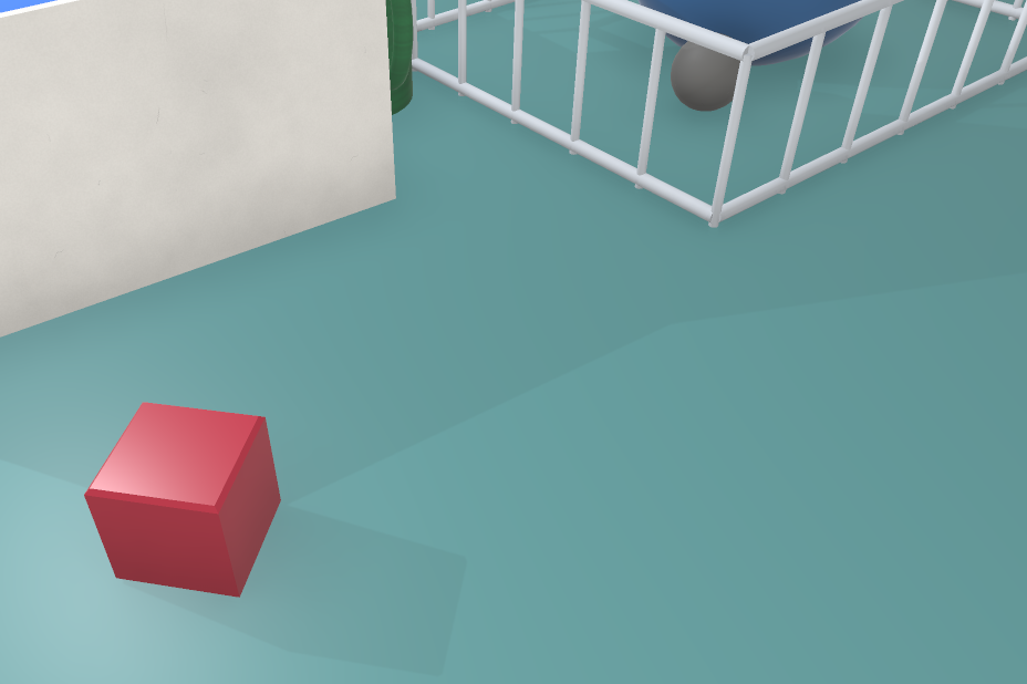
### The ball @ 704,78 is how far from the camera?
Approximately 50.2 cm

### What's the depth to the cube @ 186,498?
Approximately 26.9 cm

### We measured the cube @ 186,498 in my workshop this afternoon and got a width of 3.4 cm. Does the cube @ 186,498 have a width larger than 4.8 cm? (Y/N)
N

